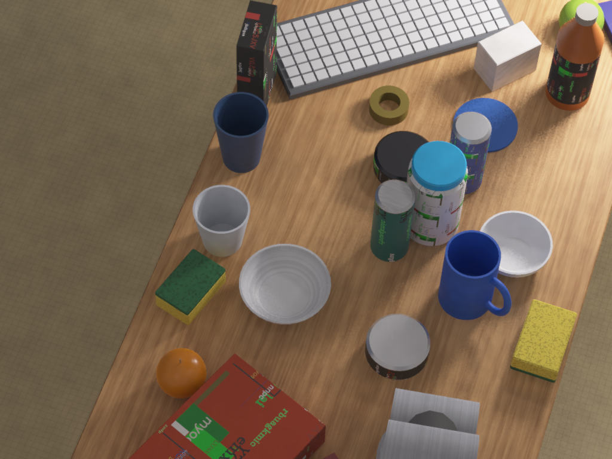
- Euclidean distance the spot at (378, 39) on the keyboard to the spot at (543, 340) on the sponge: 0.55 m.
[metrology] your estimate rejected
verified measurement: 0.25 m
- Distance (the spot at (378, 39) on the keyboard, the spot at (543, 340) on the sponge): 0.25 m.
